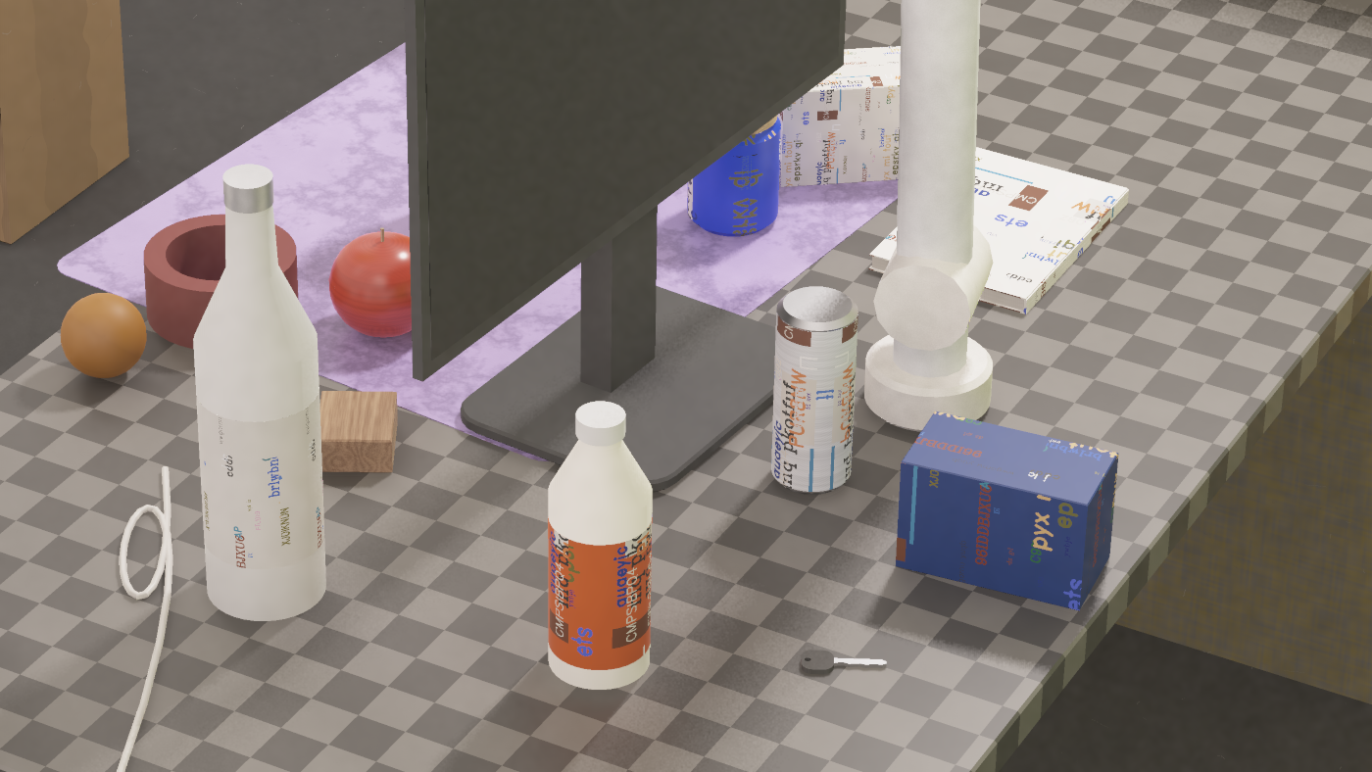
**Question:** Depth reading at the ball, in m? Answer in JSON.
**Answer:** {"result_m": 2.84}

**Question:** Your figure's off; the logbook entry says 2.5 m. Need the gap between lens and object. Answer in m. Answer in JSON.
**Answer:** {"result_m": 2.5}

